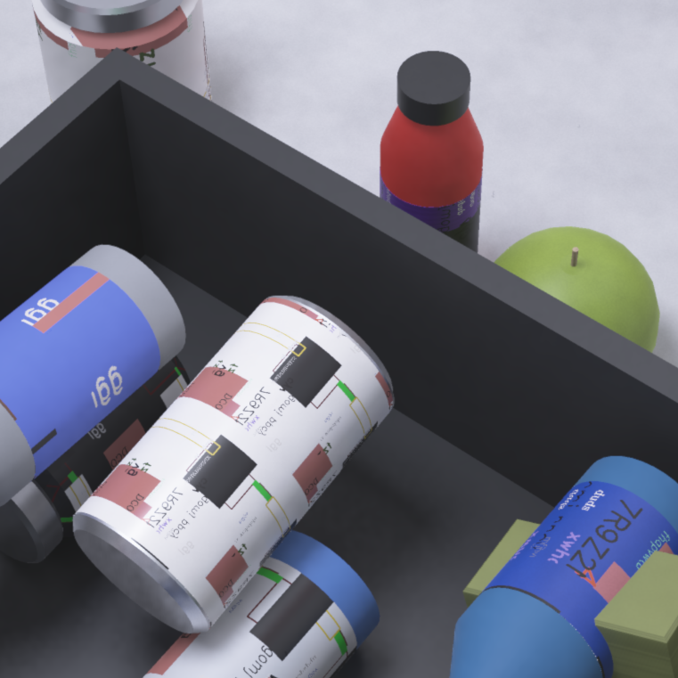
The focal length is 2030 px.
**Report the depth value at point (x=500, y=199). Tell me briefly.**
The z-distance from the camera to point (x=500, y=199) is 96.4 centimetres.

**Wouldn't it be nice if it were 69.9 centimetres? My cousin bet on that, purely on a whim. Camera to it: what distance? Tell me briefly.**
Seen from the camera, point (x=500, y=199) lies at a depth of 96.4 centimetres.

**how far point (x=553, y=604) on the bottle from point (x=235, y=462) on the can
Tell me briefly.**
Between point (x=553, y=604) on the bottle and point (x=235, y=462) on the can, the distance is 12.8 centimetres.

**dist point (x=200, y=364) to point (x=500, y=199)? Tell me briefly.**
As the crow flies, point (x=200, y=364) to point (x=500, y=199) is 17 centimetres.

